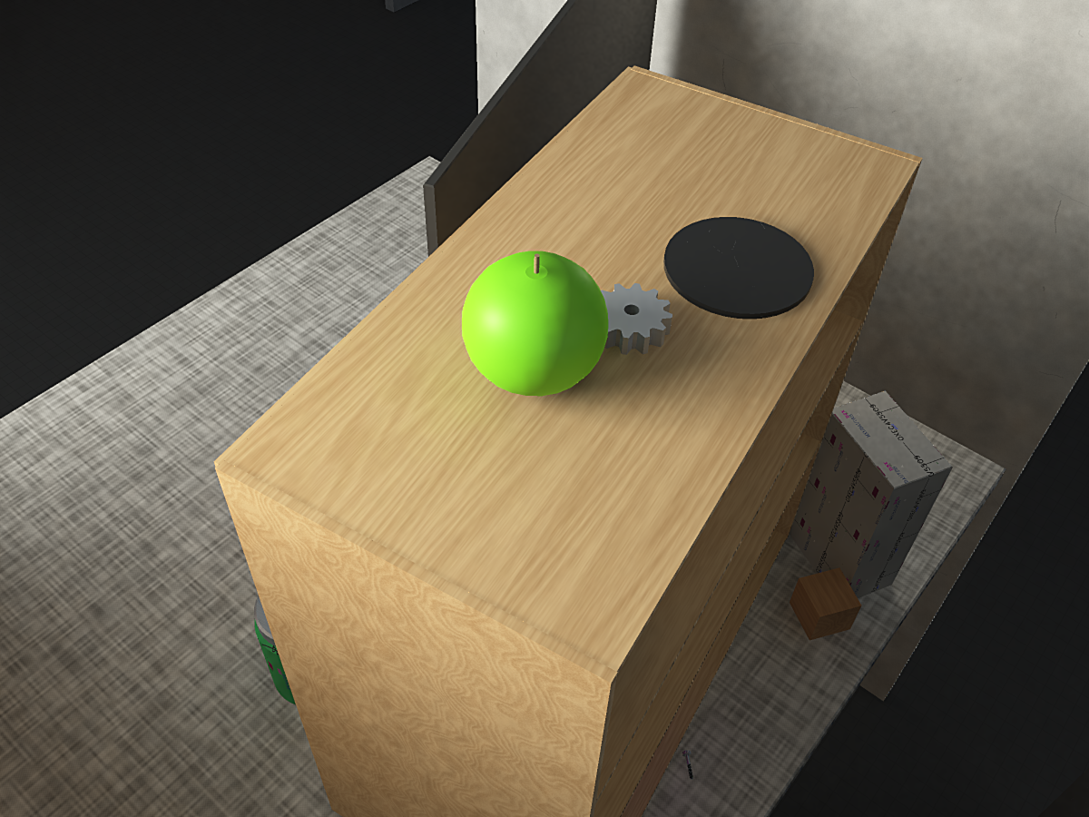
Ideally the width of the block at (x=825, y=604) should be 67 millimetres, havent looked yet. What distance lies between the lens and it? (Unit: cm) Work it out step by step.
Actual size ≈ 5.4 cm
Edge pixels: (798, 617), (851, 589)
Apparent size = √((851 − 798)² + (617 − 589)²) = 60 px
Focal length ≈ 1020 px
Distance from the camera = focal length × actual size / apparent size = 1020 × 5.4 / 60 = 91.8 cm
